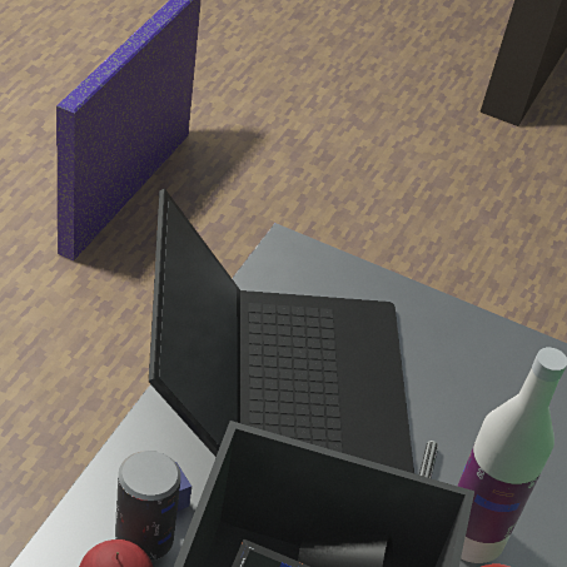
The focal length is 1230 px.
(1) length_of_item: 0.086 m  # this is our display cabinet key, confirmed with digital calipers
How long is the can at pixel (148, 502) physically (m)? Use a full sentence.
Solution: The true length of the can at pixel (148, 502), not its pixel size, is 0.11 m.
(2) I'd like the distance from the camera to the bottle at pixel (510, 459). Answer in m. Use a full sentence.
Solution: In camera coordinates, the bottle at pixel (510, 459) has a depth of 1.26 m.
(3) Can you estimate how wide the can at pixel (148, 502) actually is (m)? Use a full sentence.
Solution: The physical width of the can at pixel (148, 502) comes out to 0.06 m.
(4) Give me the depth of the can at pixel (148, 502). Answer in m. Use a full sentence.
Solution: Along the camera's viewing axis, the can at pixel (148, 502) is 1.27 m out.
